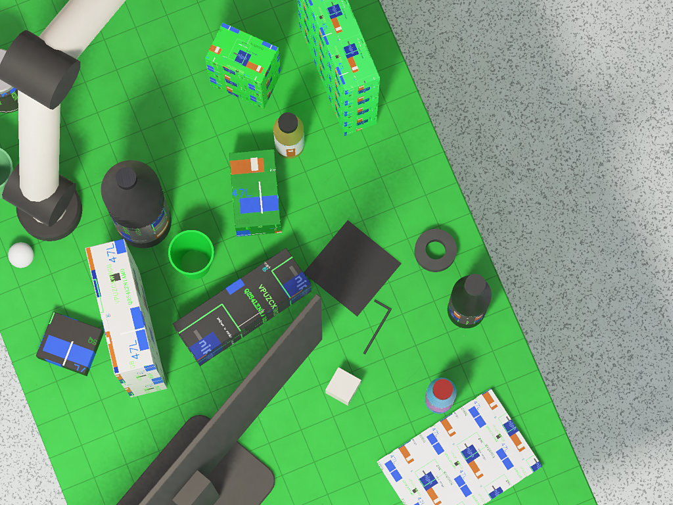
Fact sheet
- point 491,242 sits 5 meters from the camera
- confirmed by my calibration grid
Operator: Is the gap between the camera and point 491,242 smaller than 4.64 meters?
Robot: no
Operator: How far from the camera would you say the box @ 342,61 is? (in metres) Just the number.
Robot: 3.92
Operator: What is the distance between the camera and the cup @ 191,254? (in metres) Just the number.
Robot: 4.19
